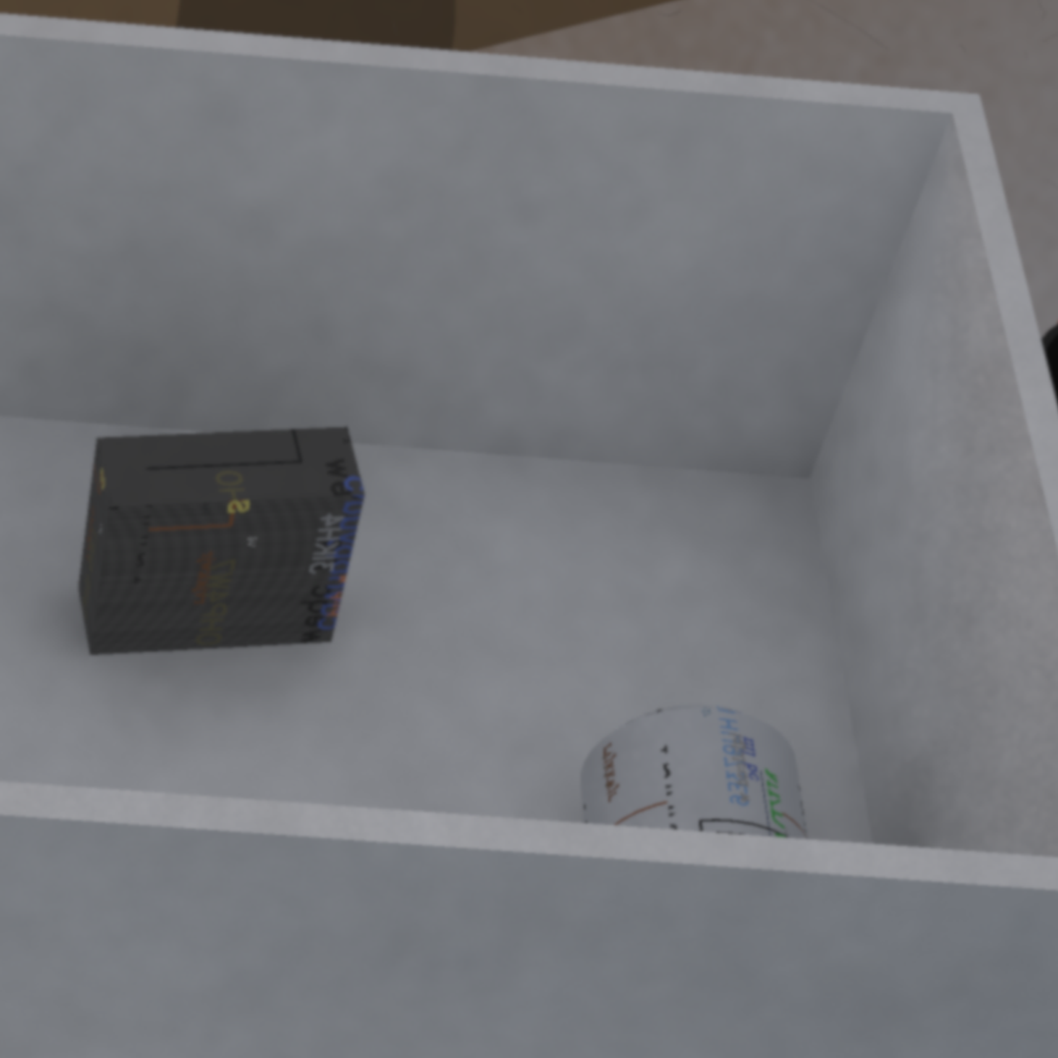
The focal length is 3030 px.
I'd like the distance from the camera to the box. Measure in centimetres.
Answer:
94.2 centimeters.
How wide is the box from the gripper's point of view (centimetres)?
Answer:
8.5 centimeters.
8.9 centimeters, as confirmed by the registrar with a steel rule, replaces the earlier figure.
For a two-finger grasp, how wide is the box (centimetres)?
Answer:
8.9 centimeters.
